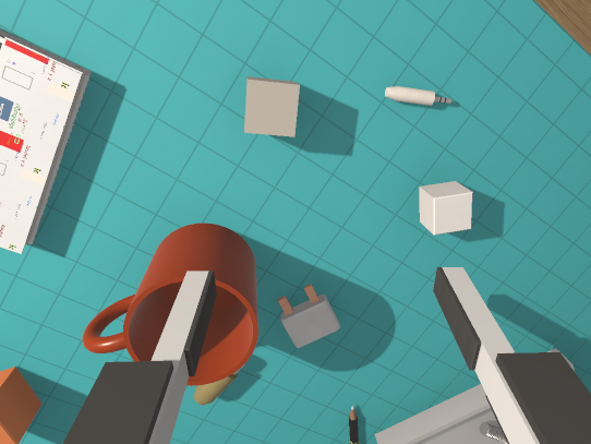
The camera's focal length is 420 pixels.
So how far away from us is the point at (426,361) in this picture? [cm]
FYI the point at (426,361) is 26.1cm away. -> 26.1cm
